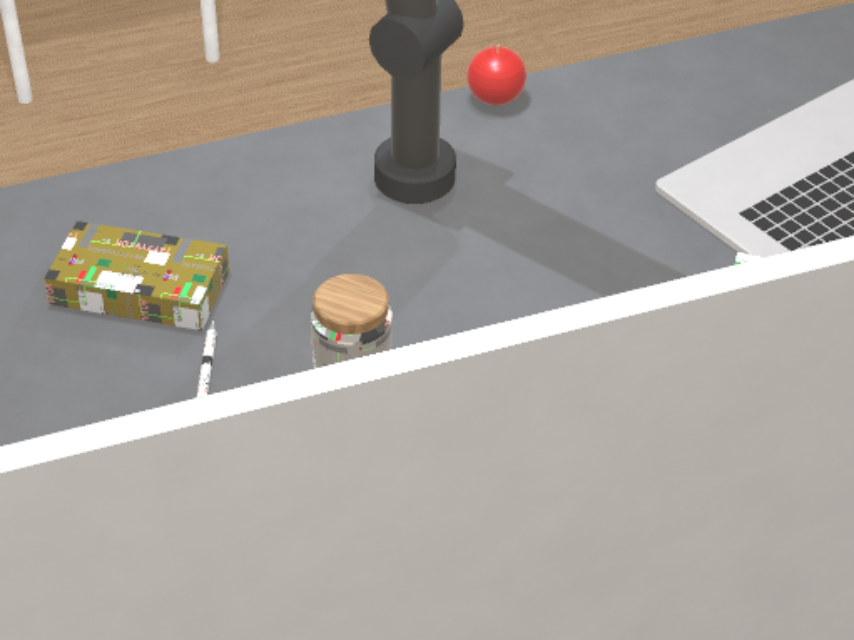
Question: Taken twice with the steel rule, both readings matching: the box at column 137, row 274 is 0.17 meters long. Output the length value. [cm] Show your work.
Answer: Real span = 17.0 cm (given)
Answer: 17.0 cm
